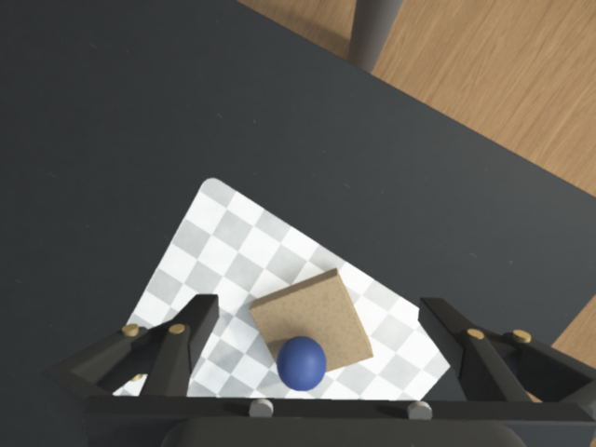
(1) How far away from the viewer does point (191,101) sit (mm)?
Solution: 347 mm.
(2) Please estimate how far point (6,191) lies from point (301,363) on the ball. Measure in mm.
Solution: 449 mm.
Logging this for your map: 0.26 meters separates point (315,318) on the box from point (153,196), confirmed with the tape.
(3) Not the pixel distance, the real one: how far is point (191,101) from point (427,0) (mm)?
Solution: 926 mm.
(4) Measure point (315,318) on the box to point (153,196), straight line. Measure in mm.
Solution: 260 mm.
